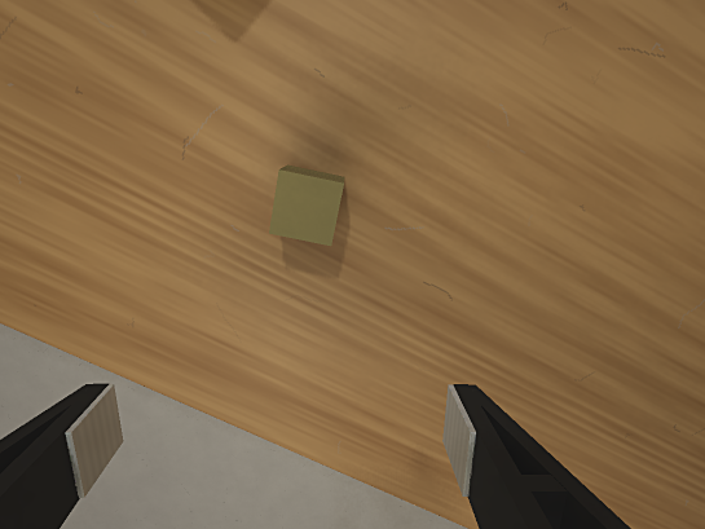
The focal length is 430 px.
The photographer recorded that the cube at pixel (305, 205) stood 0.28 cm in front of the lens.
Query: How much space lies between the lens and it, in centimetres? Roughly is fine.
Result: That 0.28 cm doesn't fit this picture. I'd estimate 17 cm.
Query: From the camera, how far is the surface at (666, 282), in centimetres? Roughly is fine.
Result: ~21 cm
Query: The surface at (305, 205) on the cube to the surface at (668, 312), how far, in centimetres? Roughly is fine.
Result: ~19 cm
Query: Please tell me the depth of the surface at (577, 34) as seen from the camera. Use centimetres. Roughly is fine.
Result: ~18 cm
